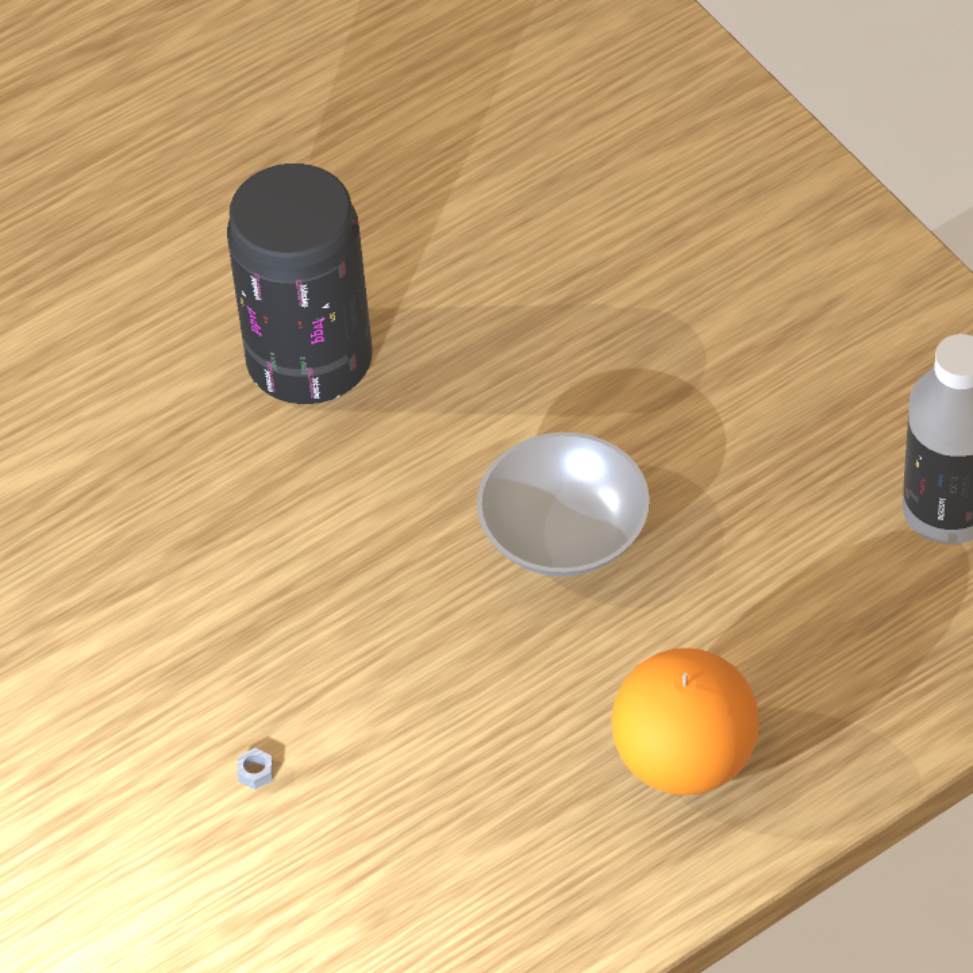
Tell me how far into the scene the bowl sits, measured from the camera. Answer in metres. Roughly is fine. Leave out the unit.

2.4

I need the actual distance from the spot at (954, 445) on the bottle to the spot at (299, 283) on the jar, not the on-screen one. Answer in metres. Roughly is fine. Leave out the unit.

0.4

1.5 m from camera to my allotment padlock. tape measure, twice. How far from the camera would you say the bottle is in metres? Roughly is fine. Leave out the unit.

2.3

